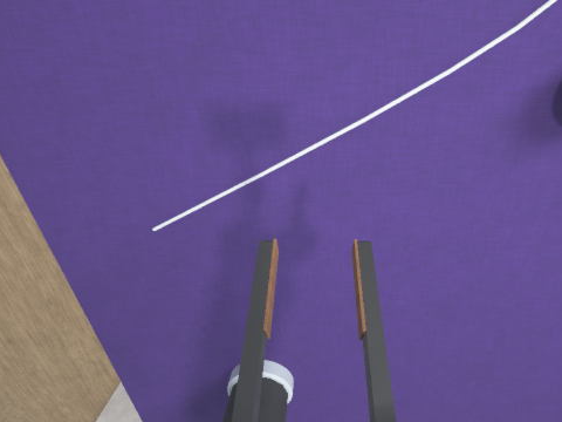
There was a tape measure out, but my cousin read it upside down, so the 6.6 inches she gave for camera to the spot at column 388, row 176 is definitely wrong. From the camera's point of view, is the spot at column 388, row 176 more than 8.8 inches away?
Yes

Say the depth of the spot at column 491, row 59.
8.3 inches

